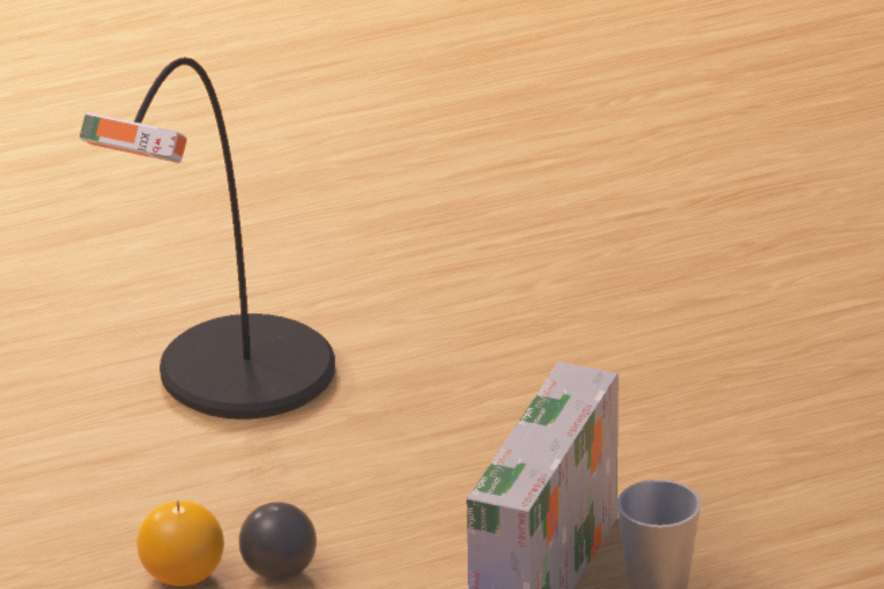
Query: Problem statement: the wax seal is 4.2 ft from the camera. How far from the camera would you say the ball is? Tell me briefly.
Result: 12.7 ft from the camera.
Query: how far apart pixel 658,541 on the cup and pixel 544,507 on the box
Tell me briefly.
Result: I'd say 0.4 ft.
